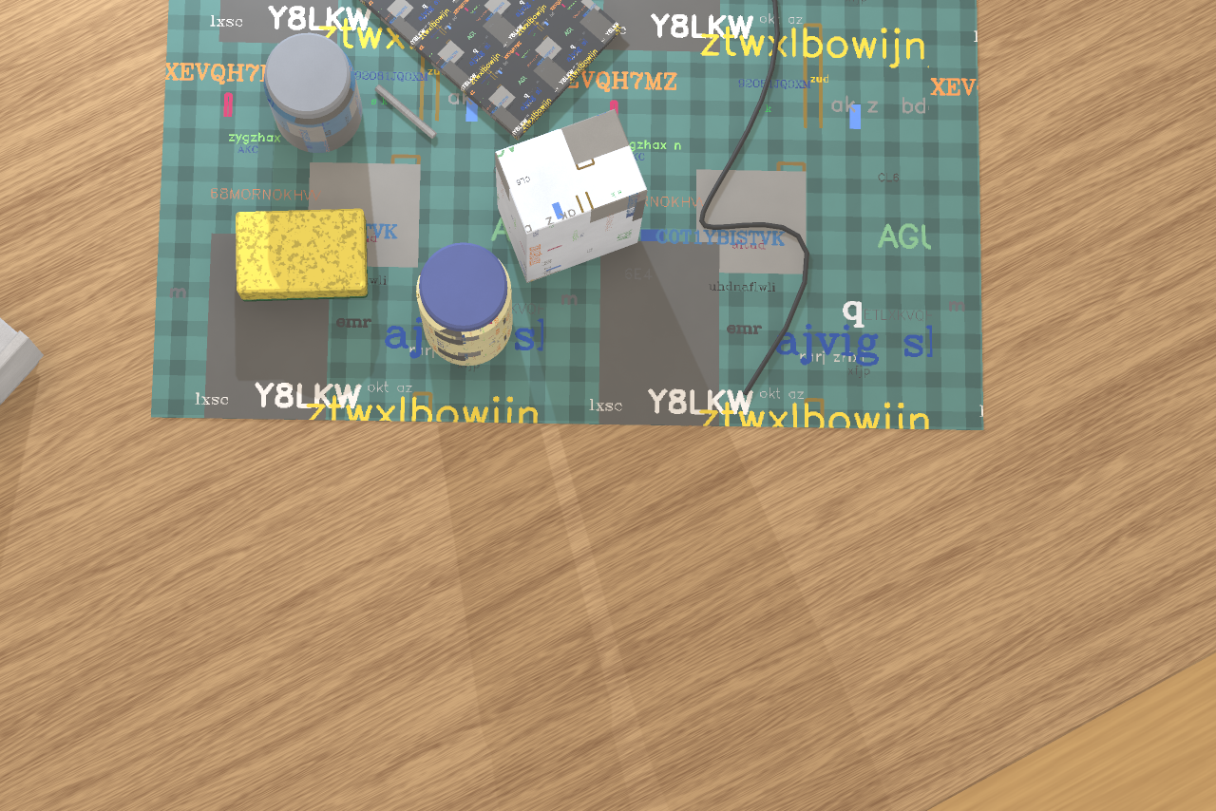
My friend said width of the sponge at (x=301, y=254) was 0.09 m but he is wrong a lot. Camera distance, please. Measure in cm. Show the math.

True size ~ 6.9 cm
Opposite edges: (300, 210), (302, 299)
Apparent size = sqrt((302 - 300)**2 + (299 - 210)**2) = 89 px
Focal length ~ 2380 px
Depth = focal length * true size / apparent size = 2380 * 6.9 / 89 = 184.5 cm
